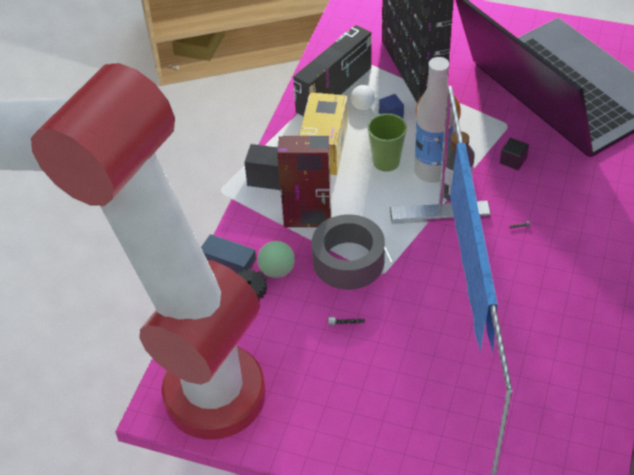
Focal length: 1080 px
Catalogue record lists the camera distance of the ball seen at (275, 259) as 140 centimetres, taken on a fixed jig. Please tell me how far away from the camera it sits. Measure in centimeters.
Depth: 140 centimetres.

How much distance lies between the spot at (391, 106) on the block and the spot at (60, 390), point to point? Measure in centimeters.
82.5 centimetres

